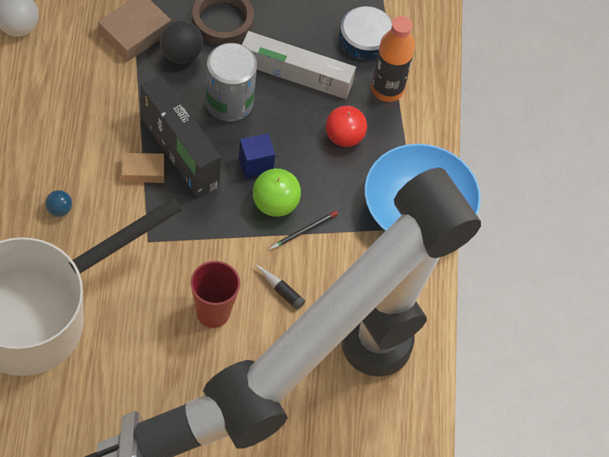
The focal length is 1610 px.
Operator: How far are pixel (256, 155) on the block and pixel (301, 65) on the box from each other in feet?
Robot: 0.6
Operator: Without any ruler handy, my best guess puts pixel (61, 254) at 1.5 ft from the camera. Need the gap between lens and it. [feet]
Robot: 7.3
